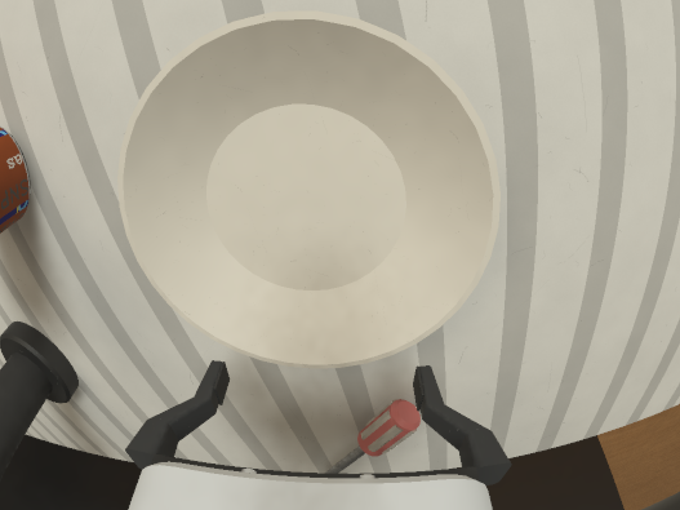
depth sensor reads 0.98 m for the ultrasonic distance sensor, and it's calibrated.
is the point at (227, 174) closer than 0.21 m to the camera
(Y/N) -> Y
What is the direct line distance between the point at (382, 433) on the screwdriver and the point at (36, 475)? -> 0.96 m
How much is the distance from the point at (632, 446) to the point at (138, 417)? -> 2.53 m
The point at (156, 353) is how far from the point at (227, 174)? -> 0.15 m
